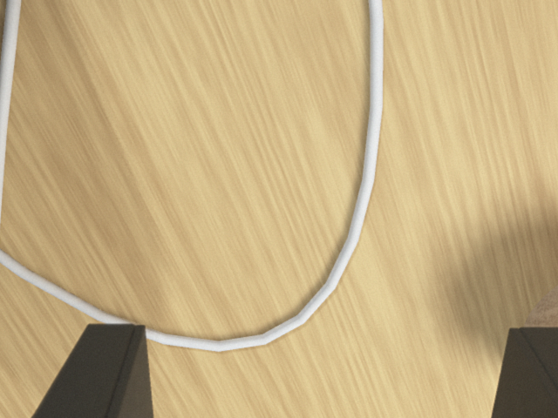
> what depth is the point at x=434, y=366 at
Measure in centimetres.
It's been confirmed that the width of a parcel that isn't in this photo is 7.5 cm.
24.2 cm.
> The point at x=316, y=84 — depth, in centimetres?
19.2 cm.
